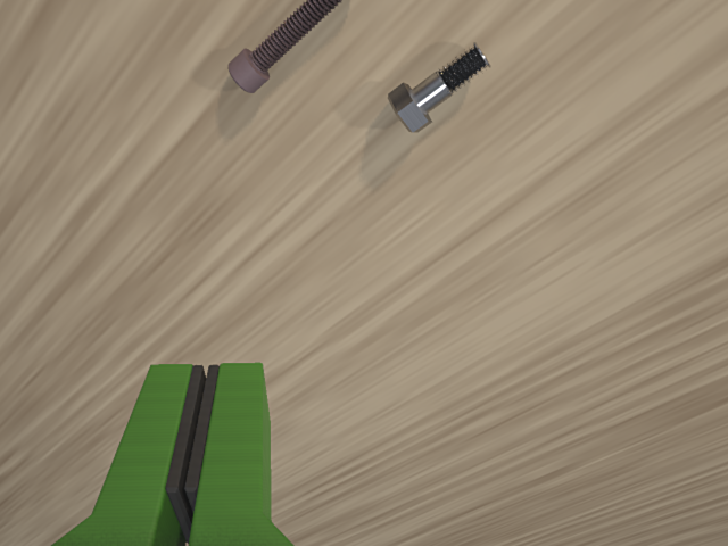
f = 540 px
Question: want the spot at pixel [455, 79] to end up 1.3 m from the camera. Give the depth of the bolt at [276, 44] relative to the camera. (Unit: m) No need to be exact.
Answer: 0.17 m

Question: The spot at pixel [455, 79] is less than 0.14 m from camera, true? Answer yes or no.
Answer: no

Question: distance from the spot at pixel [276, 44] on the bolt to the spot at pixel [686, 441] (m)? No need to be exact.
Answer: 0.32 m

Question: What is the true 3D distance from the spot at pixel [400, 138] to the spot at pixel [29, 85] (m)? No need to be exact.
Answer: 0.14 m

